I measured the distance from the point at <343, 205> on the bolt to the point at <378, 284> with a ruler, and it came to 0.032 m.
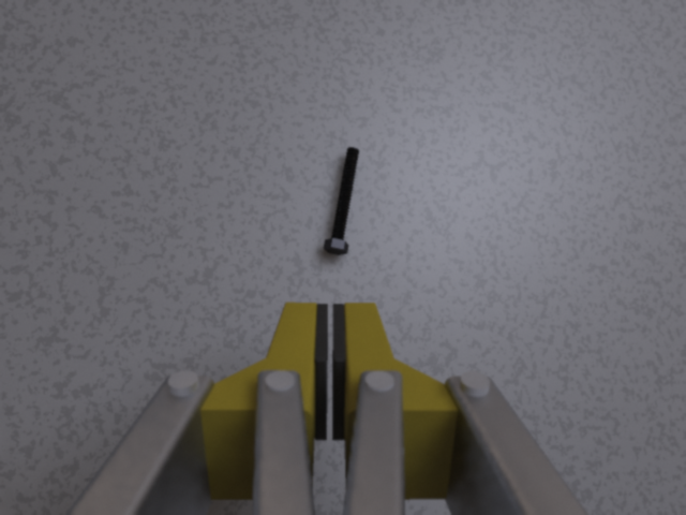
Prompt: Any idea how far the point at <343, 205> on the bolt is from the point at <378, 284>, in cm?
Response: 3.2

